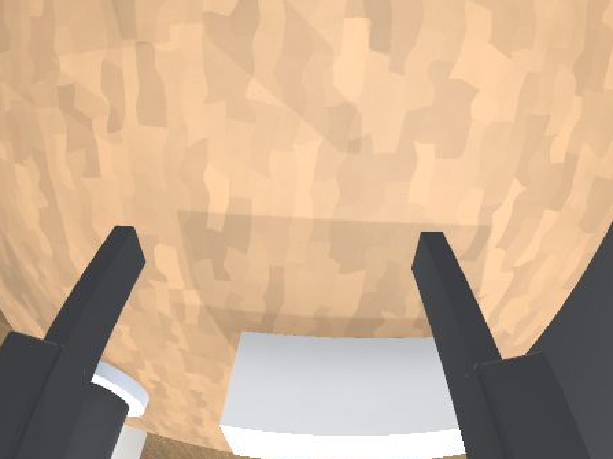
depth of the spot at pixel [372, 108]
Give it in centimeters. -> 13.3
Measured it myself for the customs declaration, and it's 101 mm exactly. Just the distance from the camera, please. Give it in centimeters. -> 10.1
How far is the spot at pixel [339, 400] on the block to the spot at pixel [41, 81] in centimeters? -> 18.3
